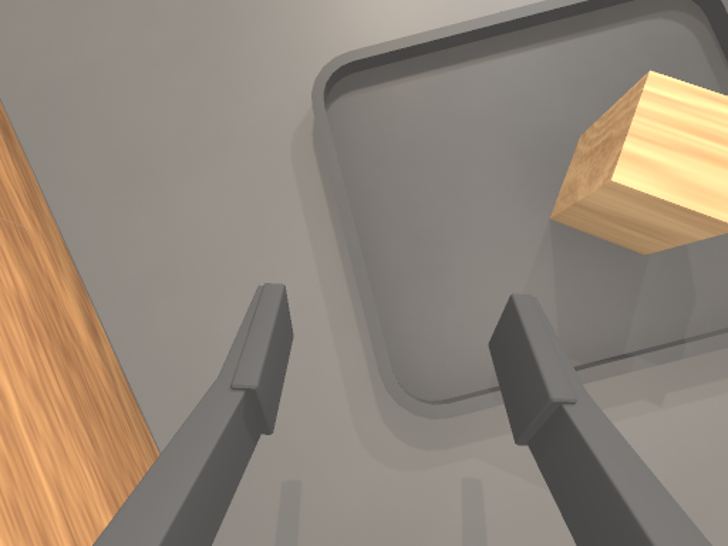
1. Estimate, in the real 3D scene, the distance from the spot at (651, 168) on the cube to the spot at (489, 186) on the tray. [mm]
about 59 mm
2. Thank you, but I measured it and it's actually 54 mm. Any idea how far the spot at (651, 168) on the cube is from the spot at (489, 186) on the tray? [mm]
54 mm
